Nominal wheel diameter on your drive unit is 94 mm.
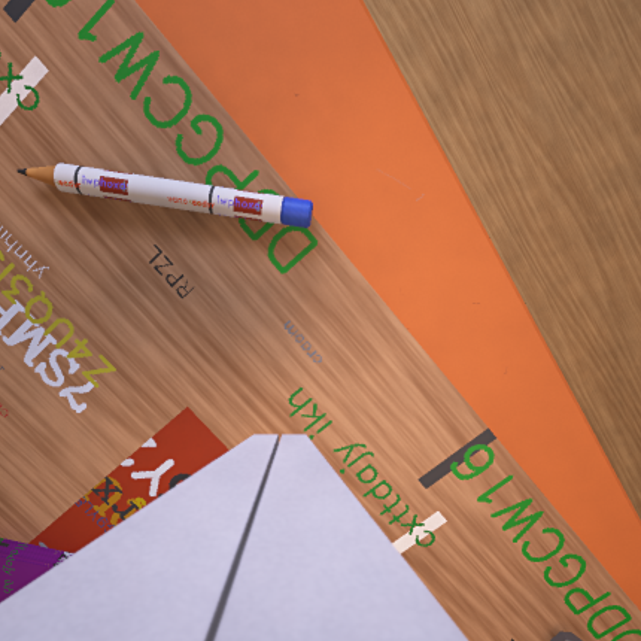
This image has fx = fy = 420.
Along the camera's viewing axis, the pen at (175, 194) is 169 mm out.
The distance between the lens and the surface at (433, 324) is 189 mm.
